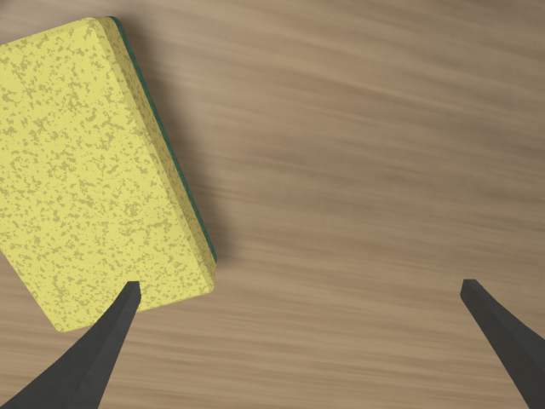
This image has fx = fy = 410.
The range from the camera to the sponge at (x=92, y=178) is 14 centimetres.
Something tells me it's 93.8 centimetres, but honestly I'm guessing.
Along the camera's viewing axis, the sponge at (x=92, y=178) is 14 centimetres out.
